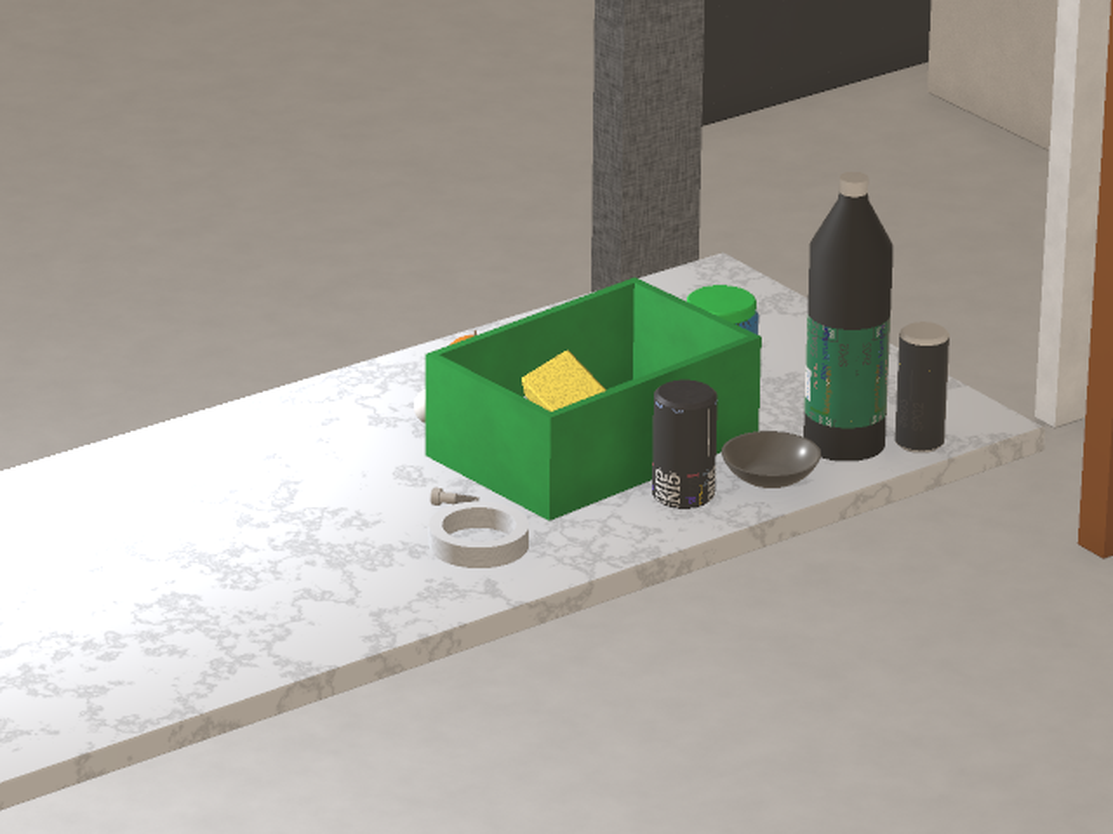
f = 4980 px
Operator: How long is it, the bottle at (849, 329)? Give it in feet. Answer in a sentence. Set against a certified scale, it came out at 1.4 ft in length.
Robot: The span of the bottle at (849, 329) along its longest direction is 1.4 ft.
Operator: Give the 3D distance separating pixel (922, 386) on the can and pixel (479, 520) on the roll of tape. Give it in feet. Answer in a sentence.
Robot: The direct distance between pixel (922, 386) on the can and pixel (479, 520) on the roll of tape works out to 2.2 ft.
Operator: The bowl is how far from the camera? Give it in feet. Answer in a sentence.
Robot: The bowl has a depth from the camera of 23.3 ft.
